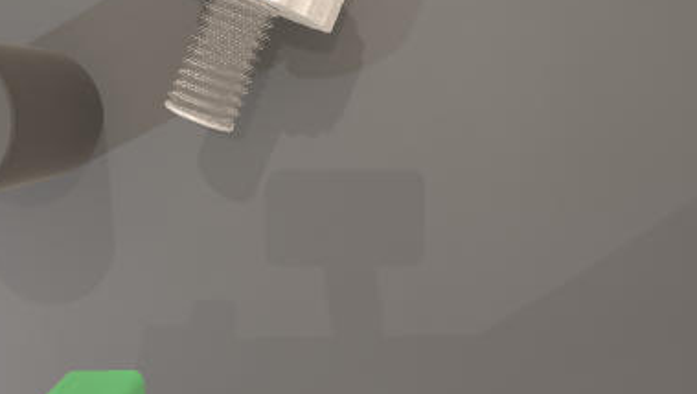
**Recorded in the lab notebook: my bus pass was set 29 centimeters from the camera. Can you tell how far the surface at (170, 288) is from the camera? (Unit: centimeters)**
20.8 centimeters

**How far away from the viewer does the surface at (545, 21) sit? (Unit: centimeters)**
19.1 centimeters

